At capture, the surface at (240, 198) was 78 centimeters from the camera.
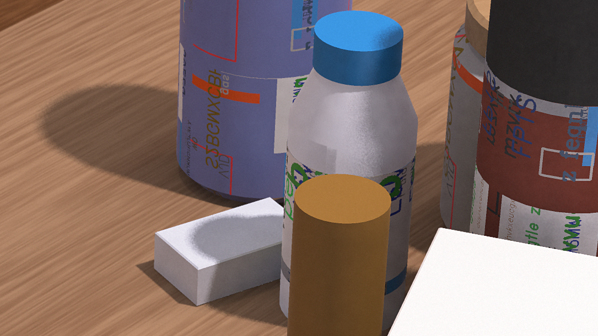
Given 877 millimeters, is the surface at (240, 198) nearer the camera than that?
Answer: Yes.
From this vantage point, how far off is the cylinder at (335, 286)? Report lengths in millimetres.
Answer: 665 millimeters.
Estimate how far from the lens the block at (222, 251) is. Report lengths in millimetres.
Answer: 736 millimeters.
